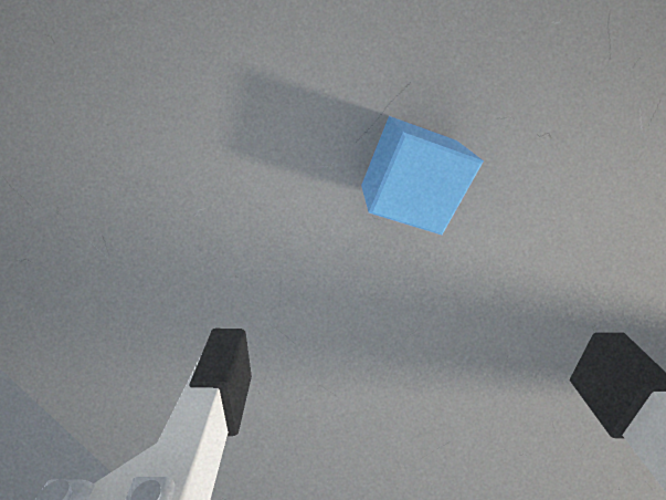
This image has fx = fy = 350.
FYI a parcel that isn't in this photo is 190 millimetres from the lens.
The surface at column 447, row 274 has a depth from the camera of 251 millimetres.
